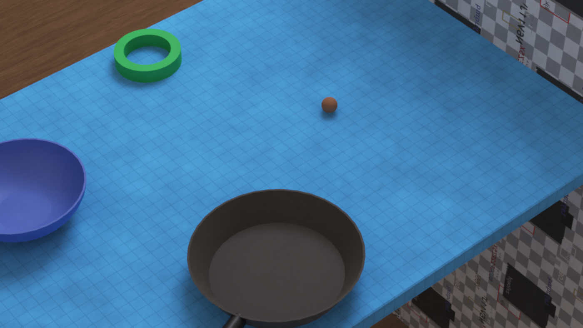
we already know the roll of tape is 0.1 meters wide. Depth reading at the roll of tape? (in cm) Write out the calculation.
True span = 10.0 cm, as given
Edges: (114, 60), (181, 51)
Apparent span = √((181 − 114)² + (60 − 51)²) = 68 px
Focal length ≈ 1320 px
Distance from the camera = focal length × true span / apparent span = 1320 × 10.0 / 68 = 194.1 cm
